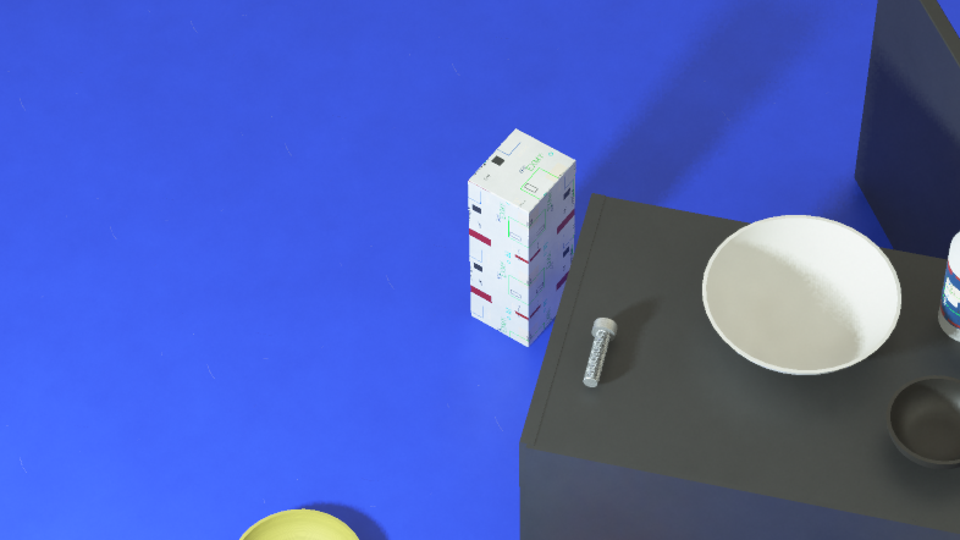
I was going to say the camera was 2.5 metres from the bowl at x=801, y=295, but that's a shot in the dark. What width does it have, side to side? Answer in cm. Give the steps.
Depth ≈ 233.2 cm
Edge pixels: (702, 295), (900, 295)
Span in the image = 900 - 702 = 198 px
Focal length ≈ 3030 px
Real span = depth * span in the image / focal length = 233.2 * 198 / 3030 = 15.2 cm
